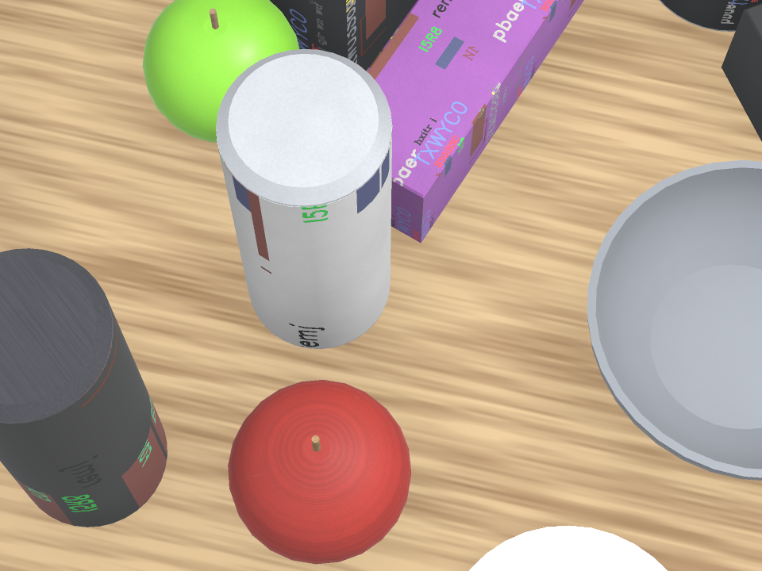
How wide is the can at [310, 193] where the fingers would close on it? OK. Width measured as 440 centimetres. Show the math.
440 centimetres can't be right, so I'll go by the picture.
Distance from the camera ~ 50.2 cm
Edge pixels: (228, 199), (390, 199)
Apparent size = 390 - 228 = 162 px
Focal length ~ 1600 px
Actual size = distance from the camera * apparent size / focal length = 50.2 * 162 / 1600 = 5.1 cm
